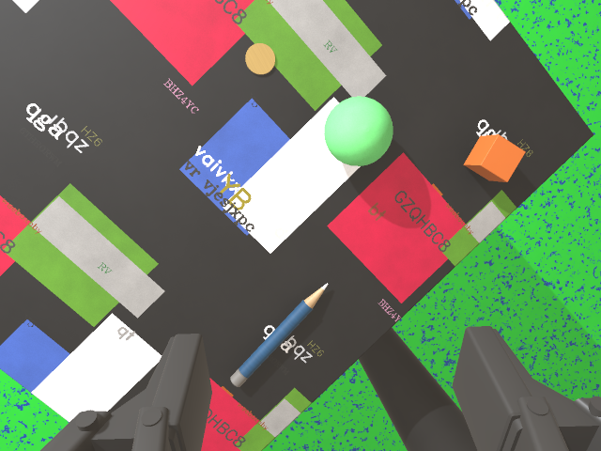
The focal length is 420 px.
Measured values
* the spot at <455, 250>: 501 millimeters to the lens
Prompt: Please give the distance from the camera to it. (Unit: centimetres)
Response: 50.1

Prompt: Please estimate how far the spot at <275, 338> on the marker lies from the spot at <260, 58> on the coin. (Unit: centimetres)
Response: 30.2

